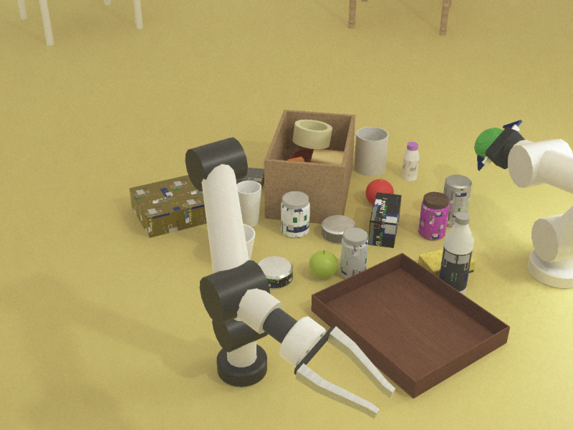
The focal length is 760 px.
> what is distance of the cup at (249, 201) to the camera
Approximately 6.2 feet
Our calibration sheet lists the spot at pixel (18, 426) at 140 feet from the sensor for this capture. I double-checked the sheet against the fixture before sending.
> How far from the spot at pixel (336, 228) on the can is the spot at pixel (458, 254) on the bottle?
Approximately 1.1 feet
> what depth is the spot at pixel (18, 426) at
I think there's been a mix-up: it looks like 4.5 feet, not 140 feet.
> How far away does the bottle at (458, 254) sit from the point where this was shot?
Approximately 5.3 feet
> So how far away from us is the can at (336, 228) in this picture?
Approximately 6.1 feet
